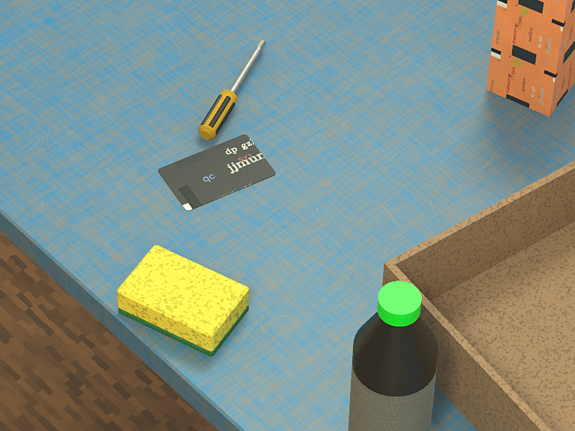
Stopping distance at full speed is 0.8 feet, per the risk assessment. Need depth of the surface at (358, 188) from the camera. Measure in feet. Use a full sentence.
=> The distance between the lens and the surface at (358, 188) is 5.8 feet.
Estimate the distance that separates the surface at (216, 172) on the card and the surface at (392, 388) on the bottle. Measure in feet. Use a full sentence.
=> Between the surface at (216, 172) on the card and the surface at (392, 388) on the bottle, the distance is 1.2 feet.
